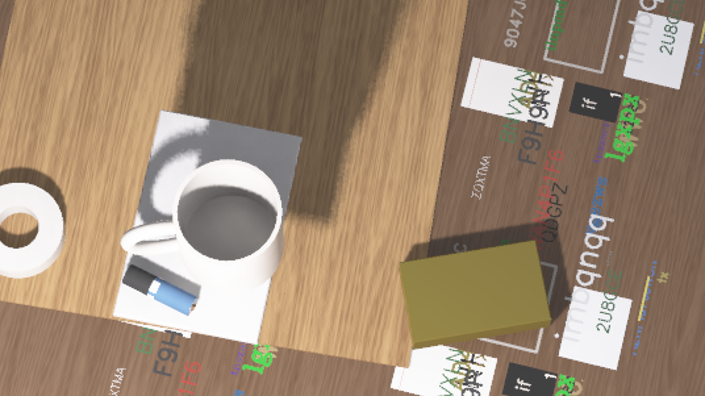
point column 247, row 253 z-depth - 1.86 meters.
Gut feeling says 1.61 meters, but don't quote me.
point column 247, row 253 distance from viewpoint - 1.86 meters.
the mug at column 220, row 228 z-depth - 1.86 meters.
